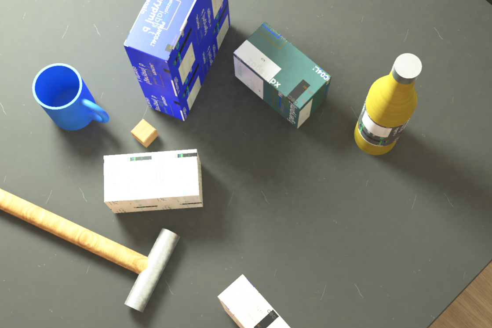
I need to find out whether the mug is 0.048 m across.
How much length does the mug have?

0.099 m

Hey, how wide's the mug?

0.063 m

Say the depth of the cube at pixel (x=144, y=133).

0.977 m

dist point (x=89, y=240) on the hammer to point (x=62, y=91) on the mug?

0.23 m

